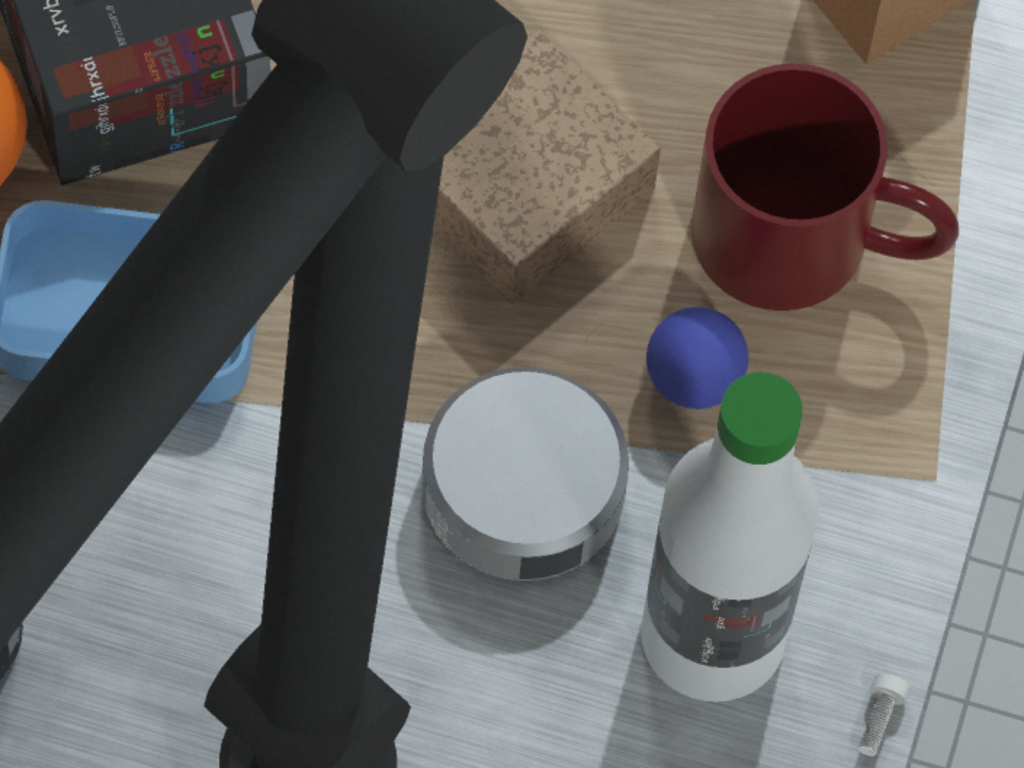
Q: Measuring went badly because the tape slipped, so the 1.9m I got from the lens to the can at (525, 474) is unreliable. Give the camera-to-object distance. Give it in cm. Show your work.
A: Real size: about 8.4 cm
Opposite edges: (423, 474), (628, 474)
Size in pixels = 628 - 423 = 205 px
Focal length: about 4630 px
Distance = focal length * real size / size in pixels = 4630 * 8.4 / 205 = 189.7 cm
